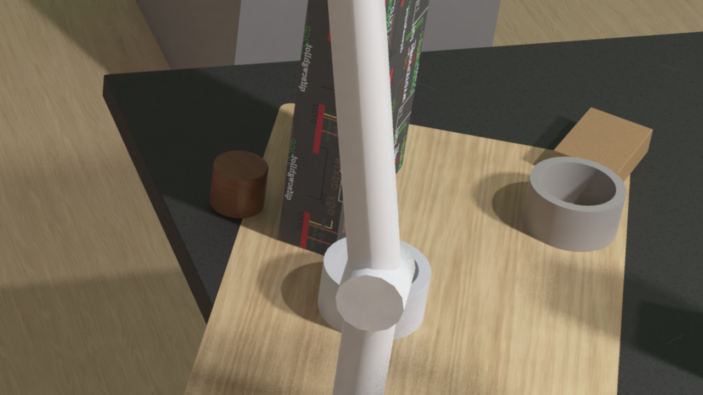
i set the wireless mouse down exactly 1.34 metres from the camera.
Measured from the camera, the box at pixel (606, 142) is 2.19 metres away.
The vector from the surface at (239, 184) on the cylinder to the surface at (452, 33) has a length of 1.31 metres.
